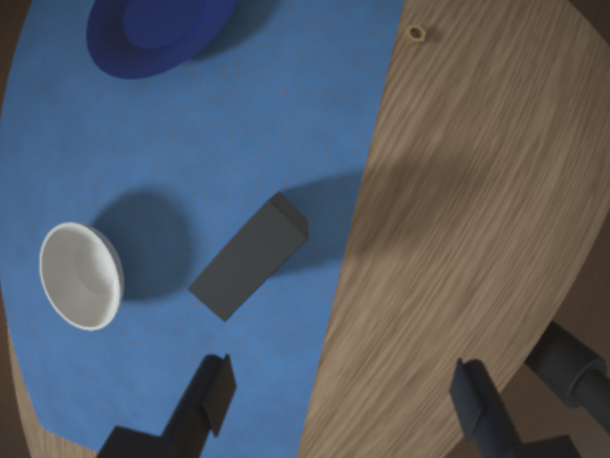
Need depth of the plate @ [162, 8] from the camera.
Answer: ~223 millimeters
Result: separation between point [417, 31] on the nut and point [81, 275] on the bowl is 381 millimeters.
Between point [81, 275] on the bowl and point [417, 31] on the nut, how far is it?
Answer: 381 millimeters
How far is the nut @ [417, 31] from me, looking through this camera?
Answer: ~229 millimeters
